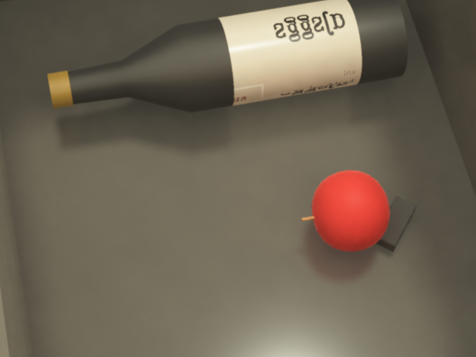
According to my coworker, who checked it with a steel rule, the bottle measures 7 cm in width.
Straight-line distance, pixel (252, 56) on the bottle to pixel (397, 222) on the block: 17 cm.
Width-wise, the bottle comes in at 7 cm.
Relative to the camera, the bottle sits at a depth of 89 cm.
